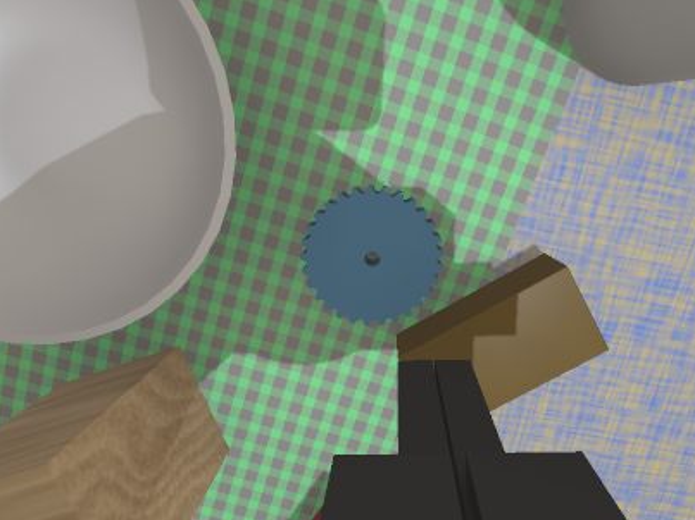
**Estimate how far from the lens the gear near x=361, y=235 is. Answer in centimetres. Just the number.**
14.5

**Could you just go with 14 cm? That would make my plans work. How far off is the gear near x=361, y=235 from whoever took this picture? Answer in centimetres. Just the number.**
14.5

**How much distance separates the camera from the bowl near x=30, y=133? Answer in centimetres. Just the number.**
15.5

